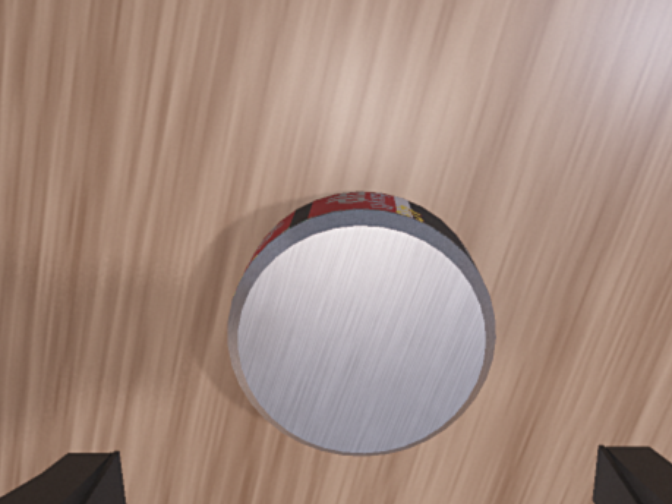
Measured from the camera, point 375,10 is 21.3 centimeters away.
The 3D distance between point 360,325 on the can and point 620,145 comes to 10.6 centimeters.
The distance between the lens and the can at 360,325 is 20.6 centimeters.
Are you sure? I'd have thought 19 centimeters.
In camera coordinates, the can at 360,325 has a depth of 20.6 centimeters.
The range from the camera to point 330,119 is 22.3 centimeters.
